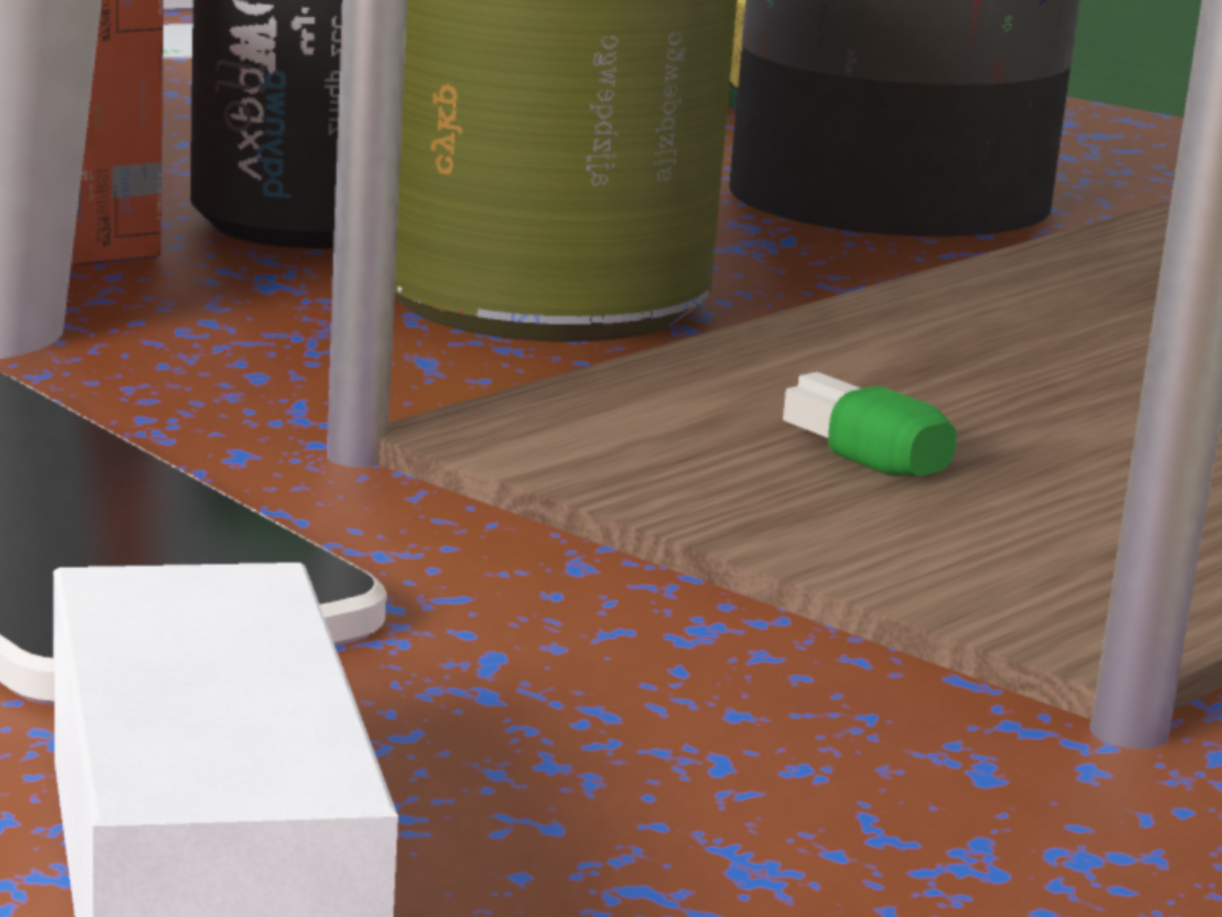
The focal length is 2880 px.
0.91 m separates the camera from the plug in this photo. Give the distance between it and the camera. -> 0.91 m
